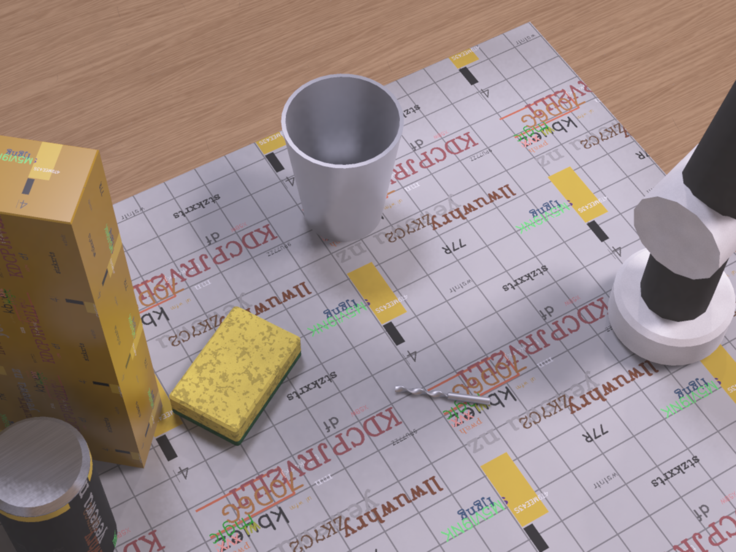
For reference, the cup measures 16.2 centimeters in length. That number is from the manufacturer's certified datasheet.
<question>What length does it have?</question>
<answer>16.2 centimeters.</answer>
